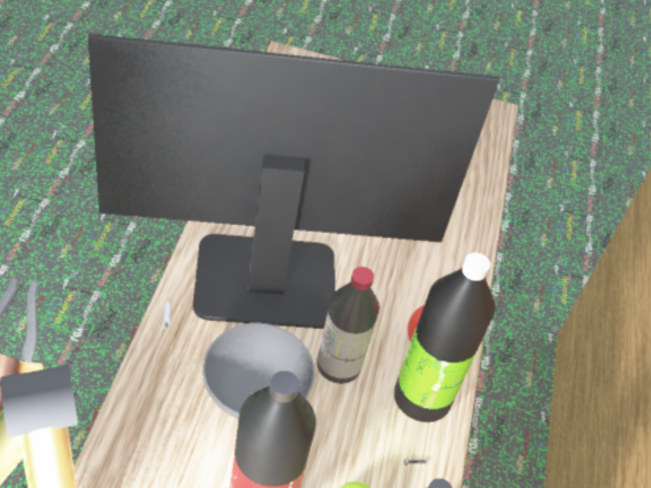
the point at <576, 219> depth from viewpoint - 262.6 centimetres.
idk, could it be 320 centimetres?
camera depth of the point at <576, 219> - 262.6 centimetres.
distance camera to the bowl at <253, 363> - 137 centimetres.
